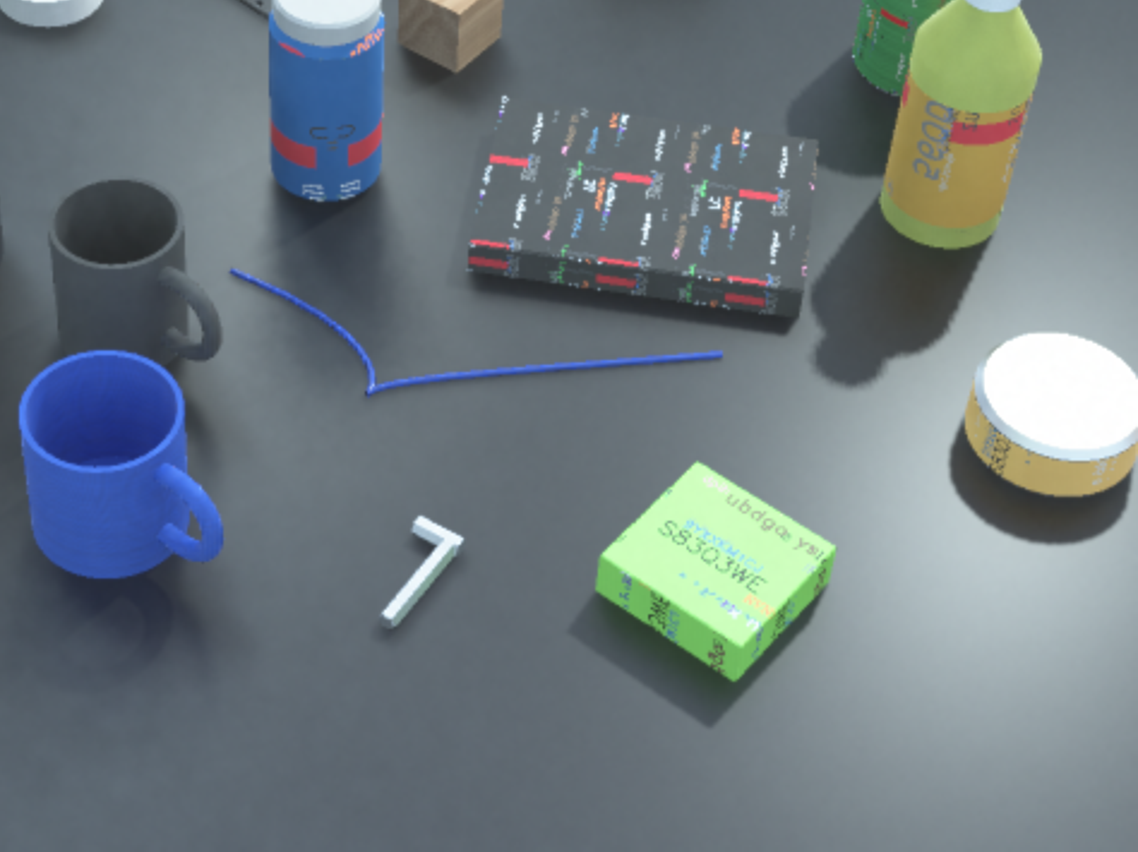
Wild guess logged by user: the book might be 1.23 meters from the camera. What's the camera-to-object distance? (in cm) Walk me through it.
Physical span: about 17.5 cm
Opposite edges: (482, 182), (808, 229)
Apparent span = sqrt((808 - 482)^2 + (229 - 182)^2) = 329 px
Focal length: about 2520 px
Depth = focal length * physical span / apparent span = 2520 * 17.5 / 329 = 134.0 cm
